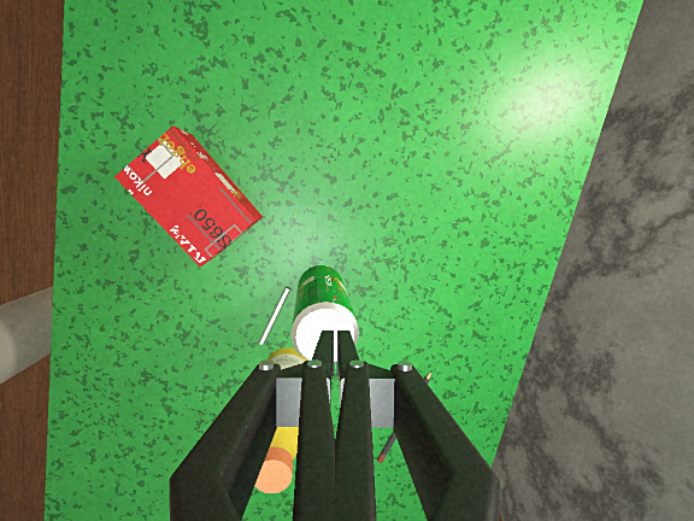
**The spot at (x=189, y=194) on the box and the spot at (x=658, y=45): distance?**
30.1 inches

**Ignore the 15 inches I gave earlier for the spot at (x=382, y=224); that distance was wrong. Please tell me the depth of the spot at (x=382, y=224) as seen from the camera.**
14.4 inches

